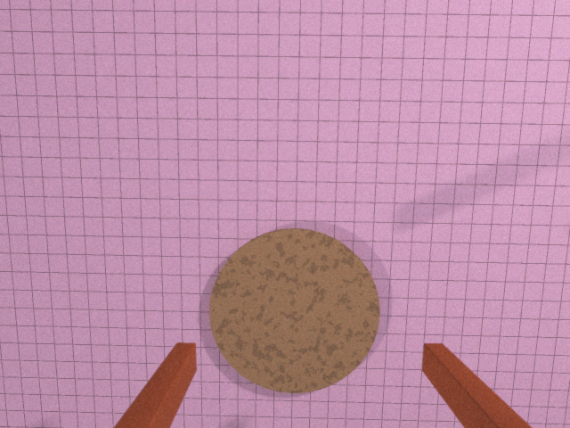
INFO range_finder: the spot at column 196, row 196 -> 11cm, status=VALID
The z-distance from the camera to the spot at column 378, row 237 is 11.1cm.
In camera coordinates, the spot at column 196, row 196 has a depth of 11cm.
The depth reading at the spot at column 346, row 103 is 10.6cm.
